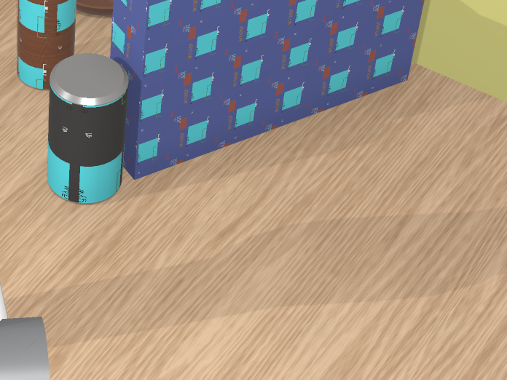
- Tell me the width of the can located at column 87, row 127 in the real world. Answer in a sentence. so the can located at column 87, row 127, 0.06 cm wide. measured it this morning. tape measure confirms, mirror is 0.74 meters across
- I think there's been a mix-up: it looks like 0.06 meters, not 0.06 cm.
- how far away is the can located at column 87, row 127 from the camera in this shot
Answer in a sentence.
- The can located at column 87, row 127 sits about 1.51 meters away.
